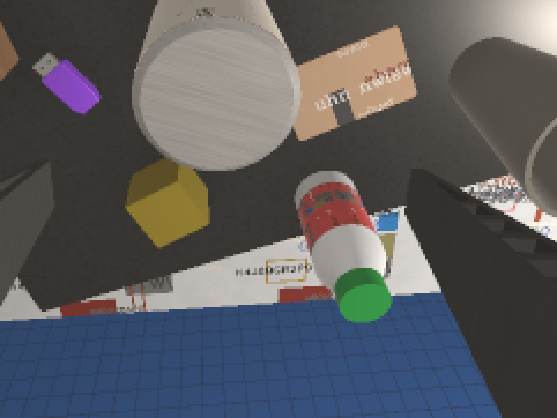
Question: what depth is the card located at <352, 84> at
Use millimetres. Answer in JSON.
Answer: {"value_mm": 334}

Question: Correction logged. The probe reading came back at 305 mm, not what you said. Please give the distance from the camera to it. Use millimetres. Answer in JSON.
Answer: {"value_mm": 305}

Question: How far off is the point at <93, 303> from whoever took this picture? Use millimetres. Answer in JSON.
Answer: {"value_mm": 386}

